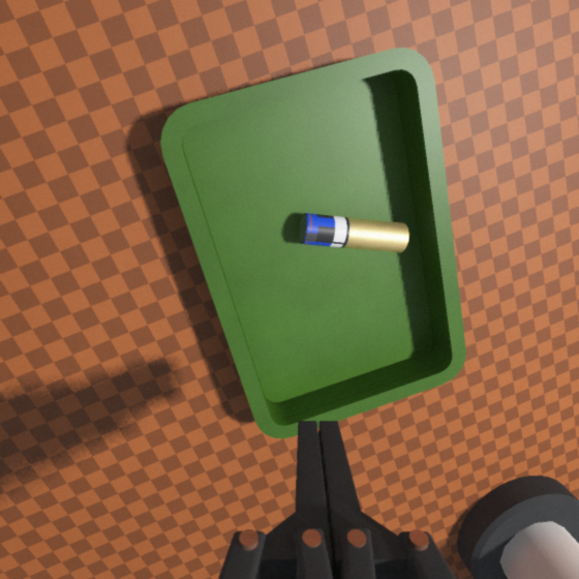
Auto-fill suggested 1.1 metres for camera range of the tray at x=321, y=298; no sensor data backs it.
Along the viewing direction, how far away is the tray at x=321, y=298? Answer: 0.232 metres.
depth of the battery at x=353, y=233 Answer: 0.209 metres.
